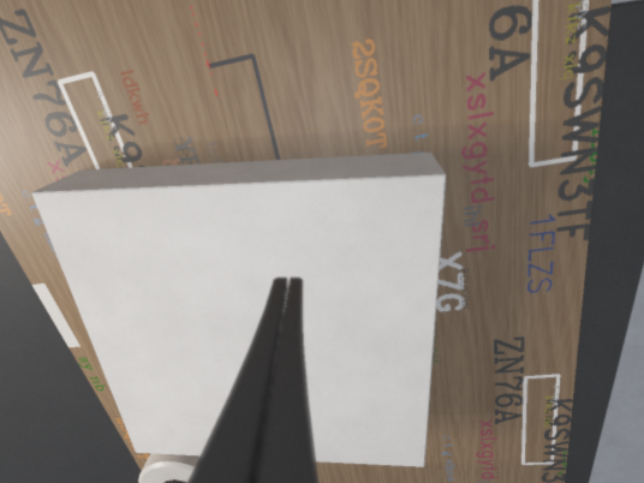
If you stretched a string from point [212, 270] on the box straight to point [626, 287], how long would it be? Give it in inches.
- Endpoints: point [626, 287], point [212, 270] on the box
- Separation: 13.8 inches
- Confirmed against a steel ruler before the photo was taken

13.8

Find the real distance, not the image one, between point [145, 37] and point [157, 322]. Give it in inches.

8.8

